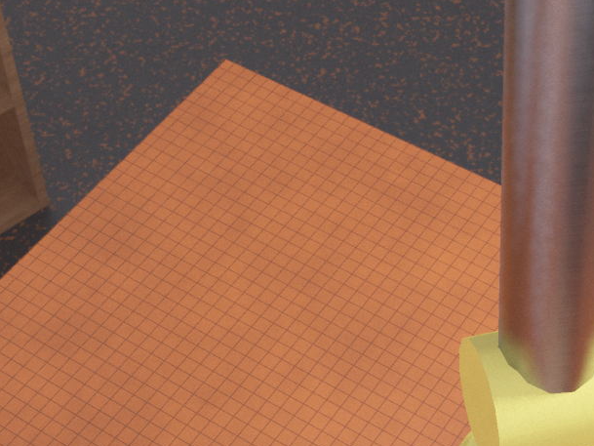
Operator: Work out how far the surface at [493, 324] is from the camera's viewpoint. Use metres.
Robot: 0.866 metres or so.
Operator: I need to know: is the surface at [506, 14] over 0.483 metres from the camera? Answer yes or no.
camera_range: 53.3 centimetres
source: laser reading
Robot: yes
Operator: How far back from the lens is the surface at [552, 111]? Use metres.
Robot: It's 0.538 metres away.
